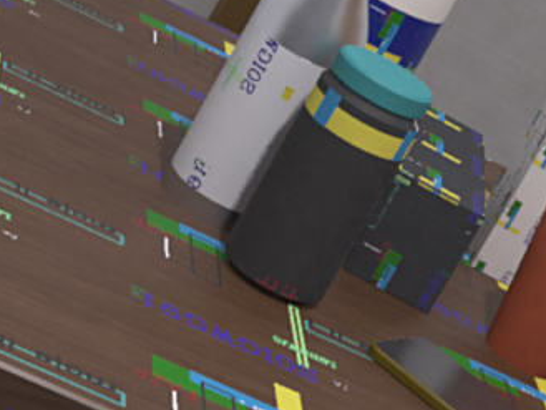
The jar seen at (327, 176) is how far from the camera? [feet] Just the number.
4.4
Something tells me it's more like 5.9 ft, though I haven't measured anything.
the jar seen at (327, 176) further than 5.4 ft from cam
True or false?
false
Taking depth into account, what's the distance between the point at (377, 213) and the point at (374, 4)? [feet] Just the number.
0.4
